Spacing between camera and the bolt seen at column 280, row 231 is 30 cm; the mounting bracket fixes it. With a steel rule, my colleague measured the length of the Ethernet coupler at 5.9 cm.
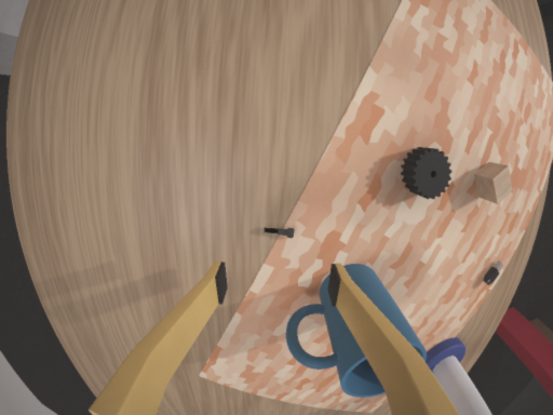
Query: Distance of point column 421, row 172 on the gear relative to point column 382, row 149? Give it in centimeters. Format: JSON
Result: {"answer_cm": 5.7}
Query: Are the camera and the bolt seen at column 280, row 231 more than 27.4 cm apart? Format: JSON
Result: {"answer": true}
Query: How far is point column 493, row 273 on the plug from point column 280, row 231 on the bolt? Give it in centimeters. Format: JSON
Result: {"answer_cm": 41}
